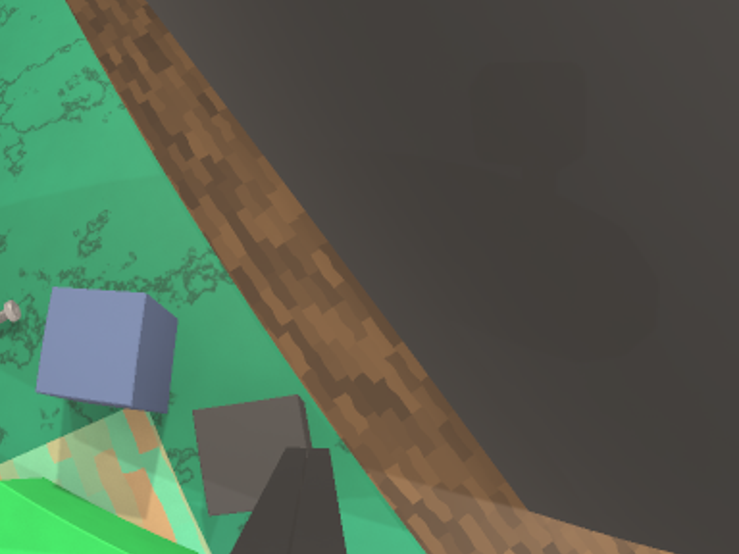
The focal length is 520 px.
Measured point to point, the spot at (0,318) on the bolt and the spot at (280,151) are 0.69 metres apart.
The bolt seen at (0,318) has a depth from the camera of 0.224 metres.
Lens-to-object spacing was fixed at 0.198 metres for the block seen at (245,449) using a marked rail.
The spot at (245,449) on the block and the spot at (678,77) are 0.253 metres apart.
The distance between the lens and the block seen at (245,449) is 0.198 metres.
